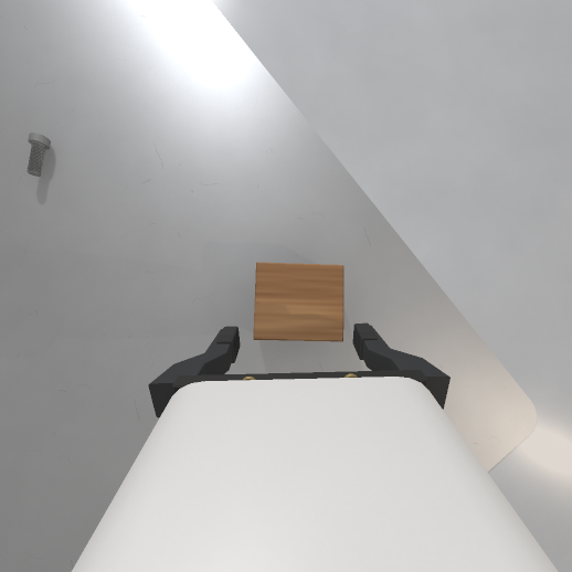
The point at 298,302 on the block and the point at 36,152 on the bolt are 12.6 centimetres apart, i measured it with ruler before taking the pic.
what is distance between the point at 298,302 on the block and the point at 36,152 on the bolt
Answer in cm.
12.6

